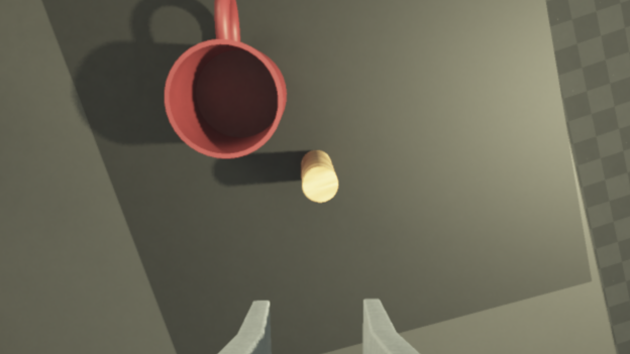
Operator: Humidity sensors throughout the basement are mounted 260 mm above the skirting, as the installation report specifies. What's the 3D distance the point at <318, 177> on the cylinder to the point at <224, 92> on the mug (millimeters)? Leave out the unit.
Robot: 116
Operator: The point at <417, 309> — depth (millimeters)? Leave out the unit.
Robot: 441
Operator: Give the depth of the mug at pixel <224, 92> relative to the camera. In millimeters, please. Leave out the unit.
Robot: 391
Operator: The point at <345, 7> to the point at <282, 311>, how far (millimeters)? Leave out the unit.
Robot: 266
